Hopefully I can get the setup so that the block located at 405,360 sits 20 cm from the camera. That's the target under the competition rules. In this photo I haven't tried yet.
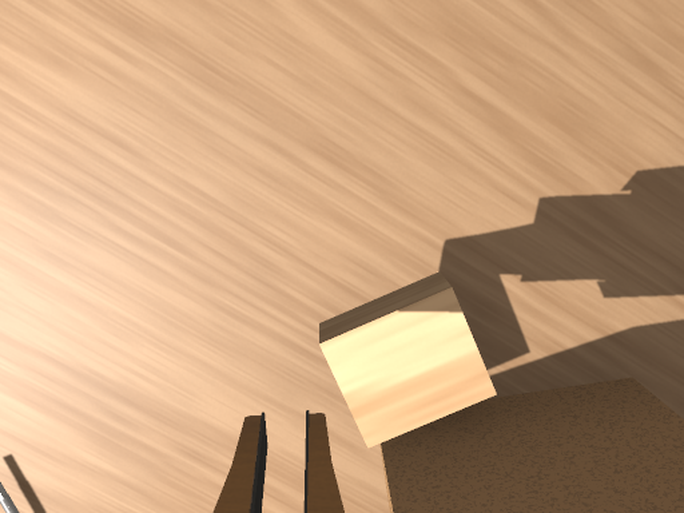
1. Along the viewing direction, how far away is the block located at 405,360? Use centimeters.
18.4 centimetres
